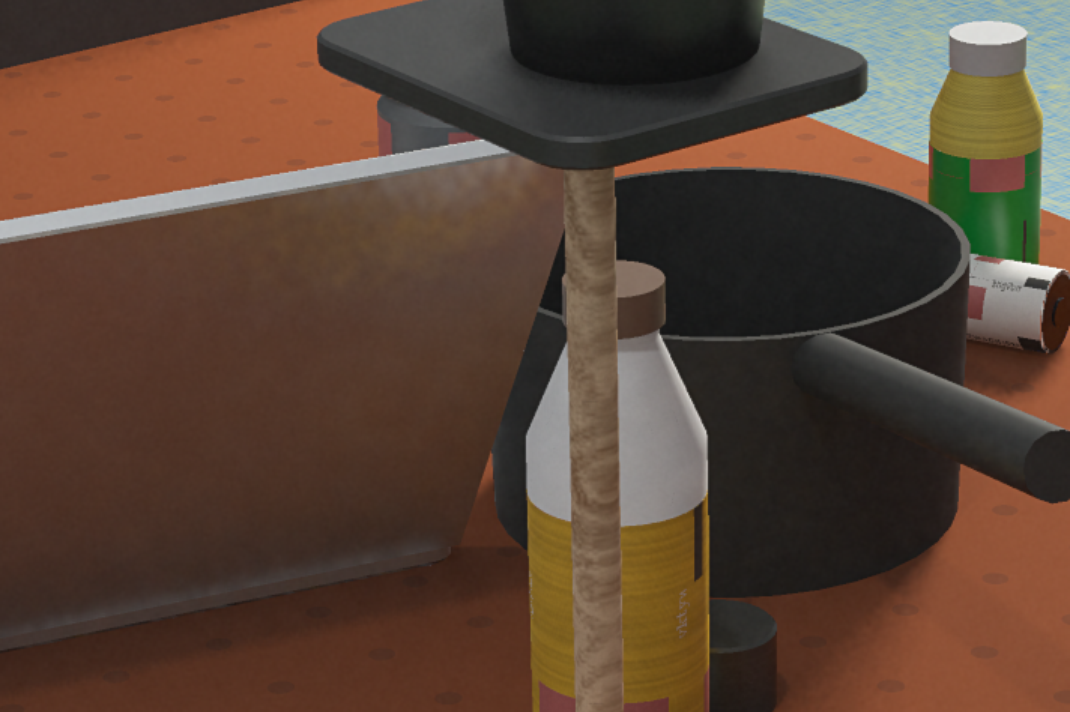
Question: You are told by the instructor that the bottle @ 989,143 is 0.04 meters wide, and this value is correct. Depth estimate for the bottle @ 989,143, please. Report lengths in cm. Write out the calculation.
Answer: Physical span = 4.0 cm (from the question)
Endpoints: (929, 143), (1042, 143)
Apparent span = 1042 - 929 = 113 px
Focal length: about 3840 px
Distance = focal length * physical span / apparent span = 3840 * 4.0 / 113 = 135.9 cm
